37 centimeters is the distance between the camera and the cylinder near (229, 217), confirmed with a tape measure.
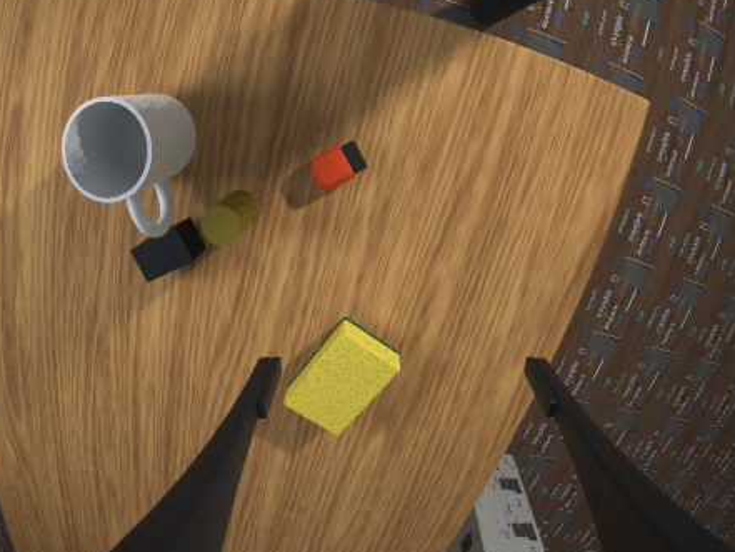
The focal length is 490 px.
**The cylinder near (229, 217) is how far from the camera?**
37 centimeters

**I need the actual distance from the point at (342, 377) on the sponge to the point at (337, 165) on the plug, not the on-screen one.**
19.4 centimeters

